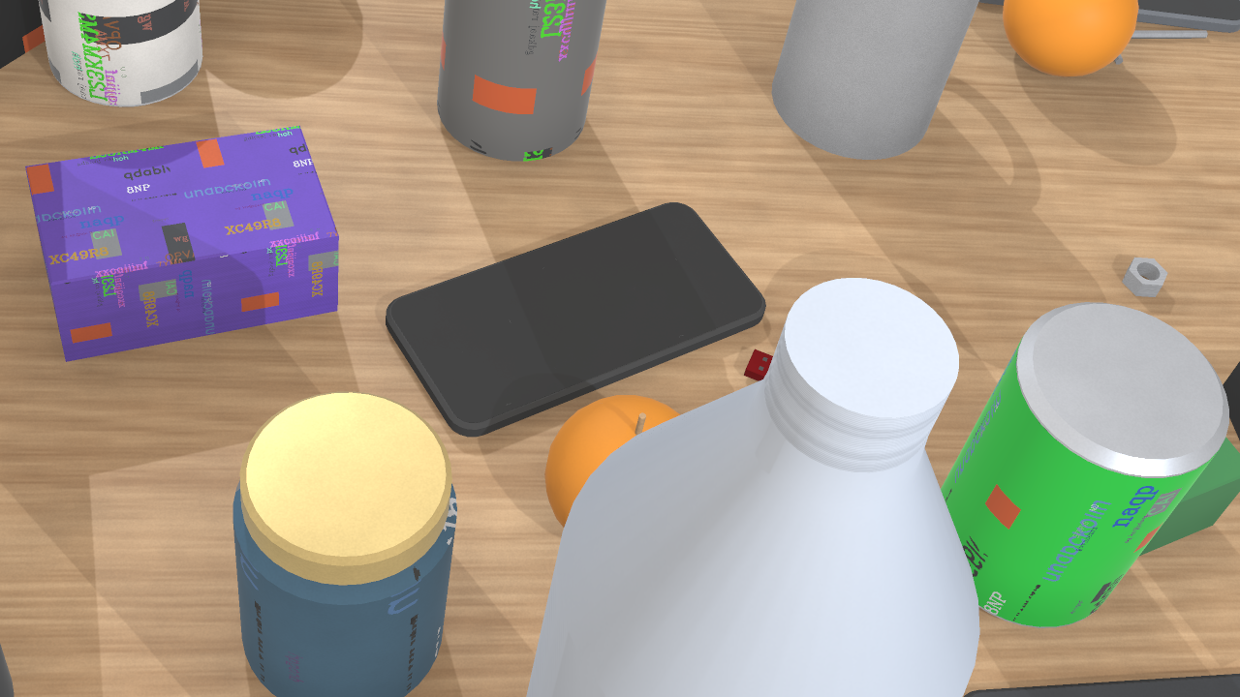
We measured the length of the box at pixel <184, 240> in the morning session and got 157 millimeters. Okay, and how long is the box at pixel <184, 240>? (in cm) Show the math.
True span = 15.7 cm (from the question)
So the length is 15.7 cm.
